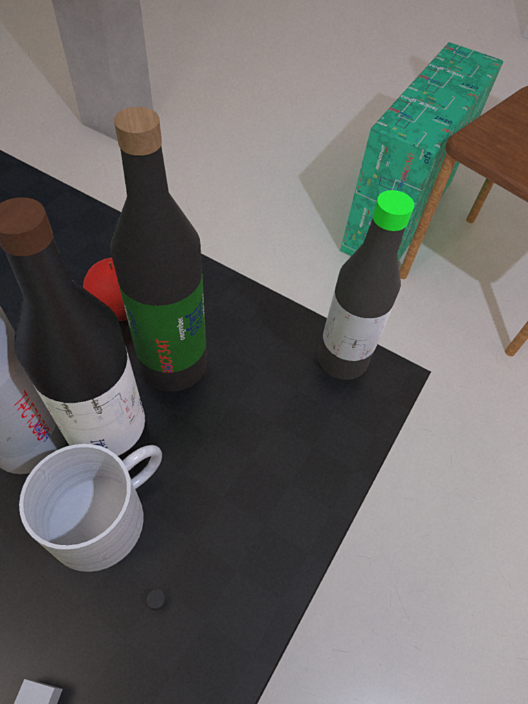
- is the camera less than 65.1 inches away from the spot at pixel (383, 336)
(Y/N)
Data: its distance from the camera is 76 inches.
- N.
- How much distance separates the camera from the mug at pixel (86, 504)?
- 25.8 inches.
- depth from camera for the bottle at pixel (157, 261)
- 21.5 inches.
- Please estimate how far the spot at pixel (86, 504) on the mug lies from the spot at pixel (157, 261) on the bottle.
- 12.7 inches.
